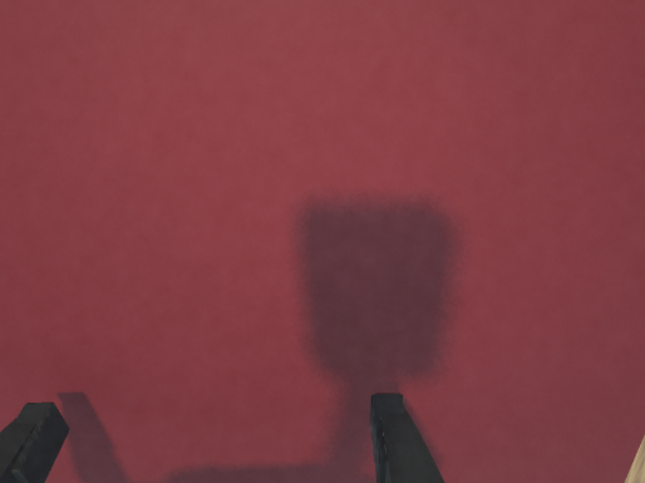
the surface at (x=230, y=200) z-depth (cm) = 10.2
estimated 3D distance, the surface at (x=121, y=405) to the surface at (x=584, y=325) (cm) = 14.6
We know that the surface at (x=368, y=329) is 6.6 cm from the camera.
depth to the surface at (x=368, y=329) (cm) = 6.6
